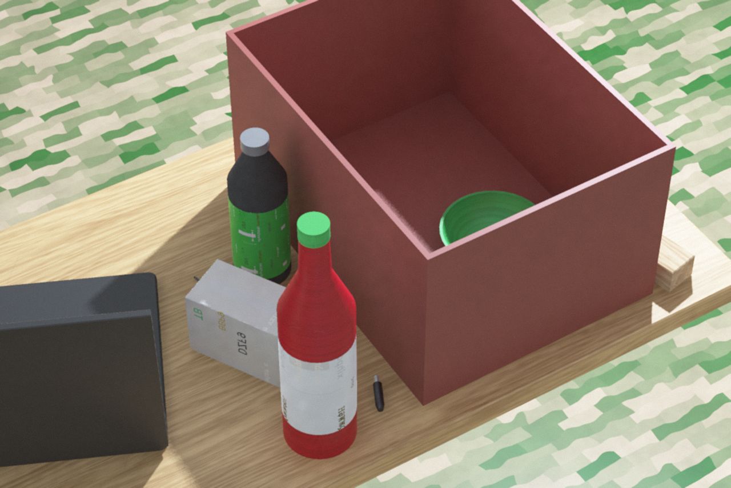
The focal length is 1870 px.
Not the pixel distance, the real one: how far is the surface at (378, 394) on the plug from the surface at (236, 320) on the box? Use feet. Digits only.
0.5
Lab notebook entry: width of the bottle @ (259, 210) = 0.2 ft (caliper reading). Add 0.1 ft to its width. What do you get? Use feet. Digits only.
0.3
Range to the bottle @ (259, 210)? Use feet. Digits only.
6.2
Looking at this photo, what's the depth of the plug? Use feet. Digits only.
6.1
